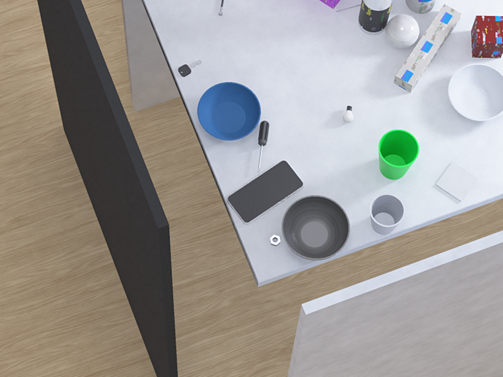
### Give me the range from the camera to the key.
3.55 metres

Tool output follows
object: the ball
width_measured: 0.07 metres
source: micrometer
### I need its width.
0.07 metres

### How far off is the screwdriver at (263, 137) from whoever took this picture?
3.44 metres

